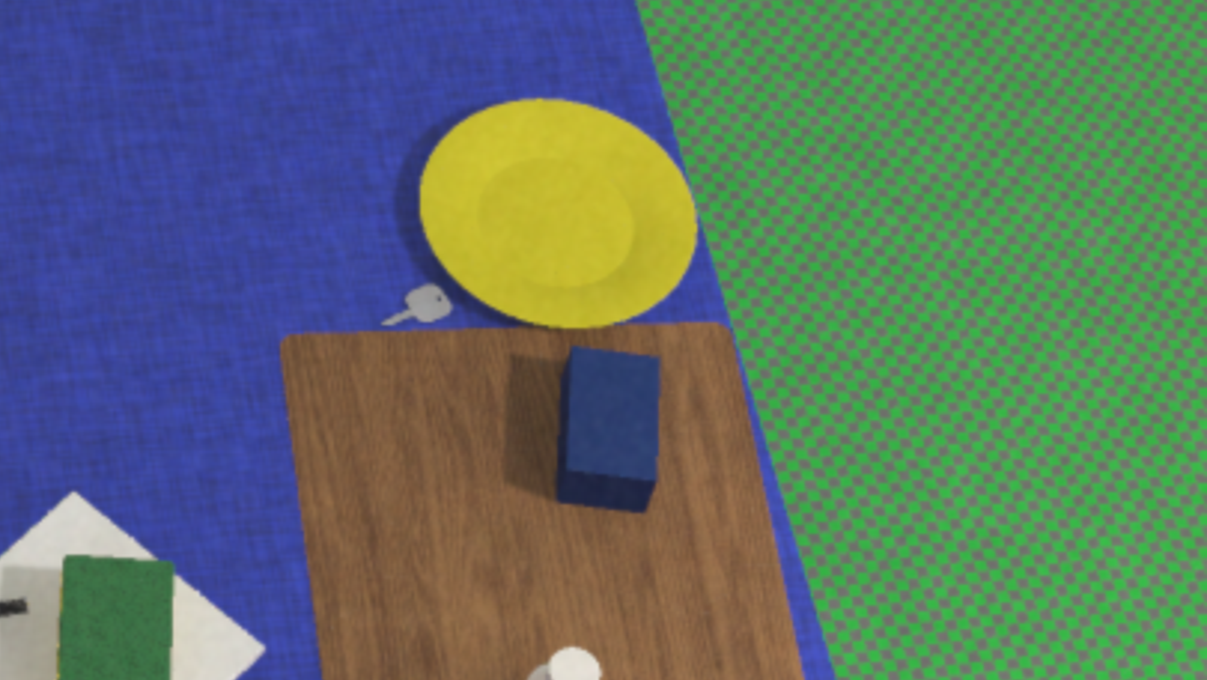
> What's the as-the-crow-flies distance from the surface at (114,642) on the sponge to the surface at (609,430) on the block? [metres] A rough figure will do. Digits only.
0.4
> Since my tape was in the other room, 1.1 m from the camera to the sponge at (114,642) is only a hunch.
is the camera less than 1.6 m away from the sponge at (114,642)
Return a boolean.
False
